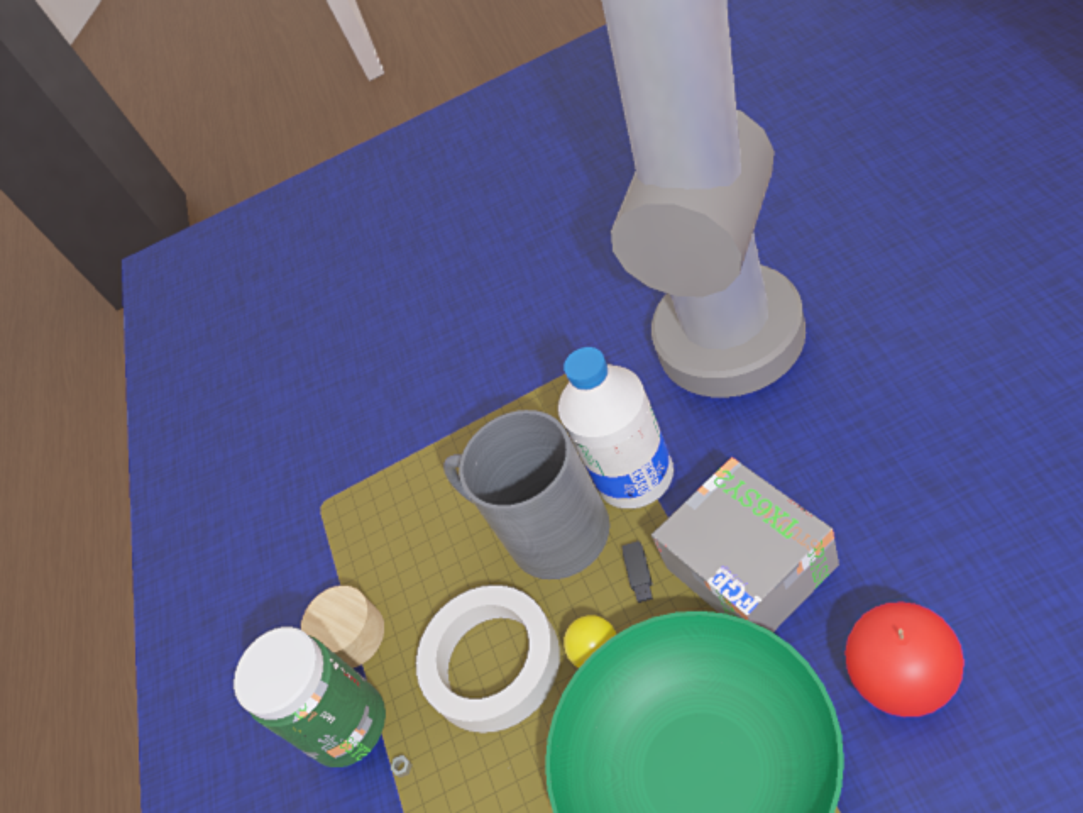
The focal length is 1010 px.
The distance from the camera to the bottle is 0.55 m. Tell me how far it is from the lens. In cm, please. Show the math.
Depth = 55.0 cm (given)
Answer: 55.0 cm
